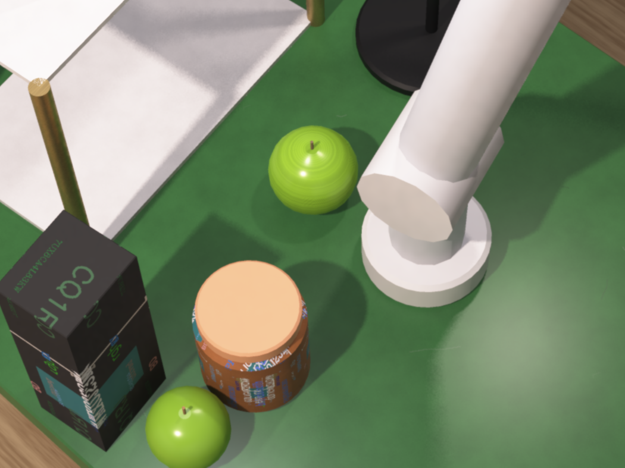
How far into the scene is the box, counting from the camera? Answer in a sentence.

It's about 1.2 metres away.

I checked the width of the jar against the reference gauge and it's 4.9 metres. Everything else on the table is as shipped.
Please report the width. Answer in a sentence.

About 0.08 metres, going by the photo. Is 4.9 metres a typo?

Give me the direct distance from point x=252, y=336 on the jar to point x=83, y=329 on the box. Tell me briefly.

~0.15 metres

